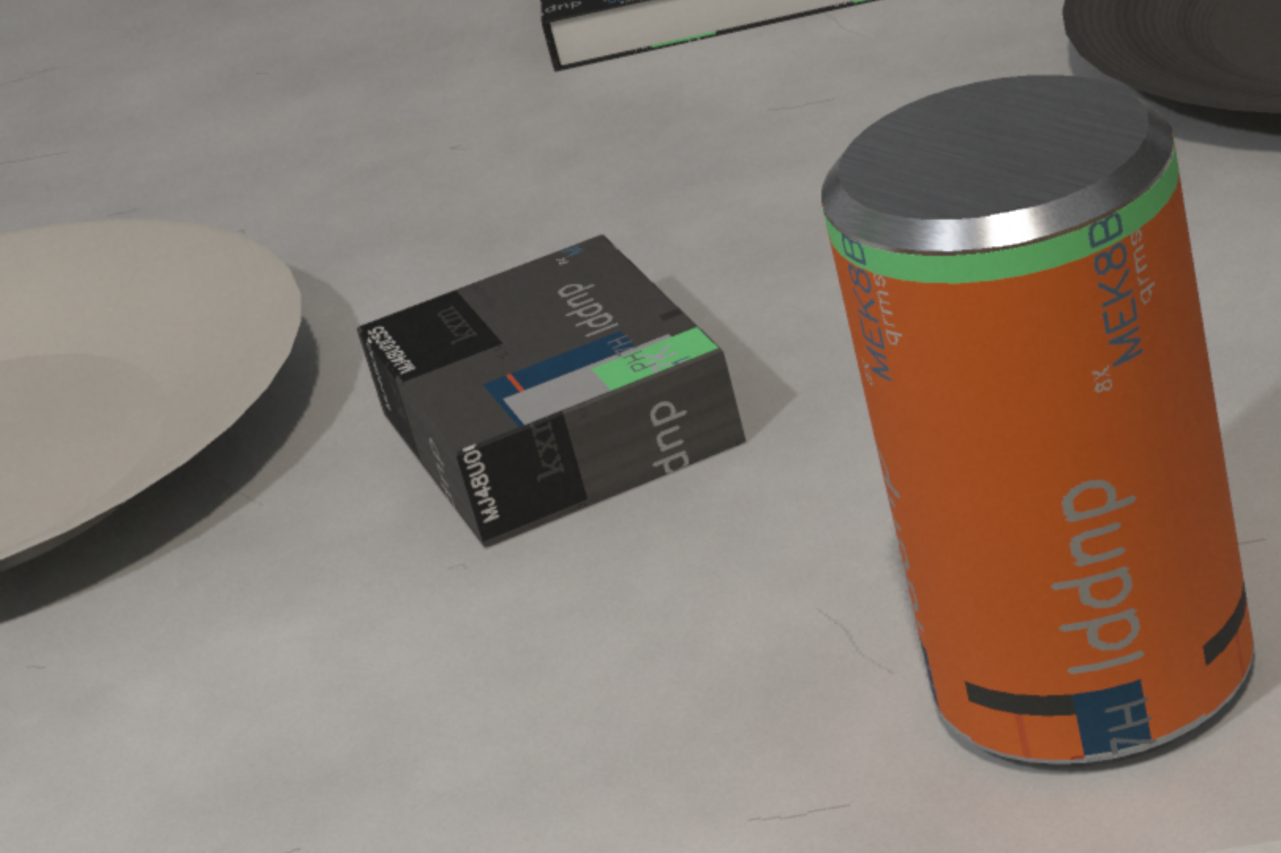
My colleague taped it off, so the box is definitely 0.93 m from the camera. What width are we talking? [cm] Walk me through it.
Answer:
Distance from the camera = 93.0 cm (given)
Endpoints: (406, 443), (697, 326)
Apparent size = √((697 − 406)² + (443 − 326)²) = 314 px
Focal length ≈ 3040 px
Actual size = distance from the camera × apparent size ÷ focal length = 93.0 × 314 ÷ 3040 = 9.6 cm
